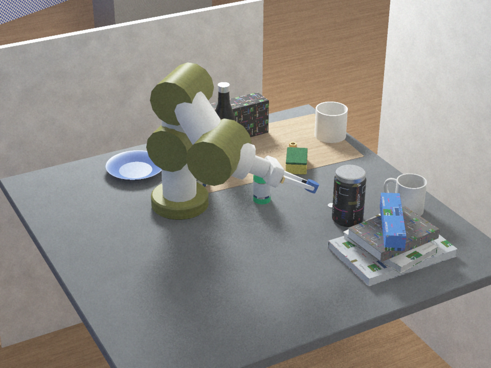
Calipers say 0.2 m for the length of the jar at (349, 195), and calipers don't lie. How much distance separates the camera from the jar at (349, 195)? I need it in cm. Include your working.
True size ≈ 20.0 cm (from the question)
Edge pixels: (347, 226), (351, 165)
Size in the image = √((351 − 347)² + (226 − 165)²) = 61 px
Focal length ≈ 940 px
Depth = focal length × true size / size in the image = 940 × 20.0 / 61 = 308.2 cm
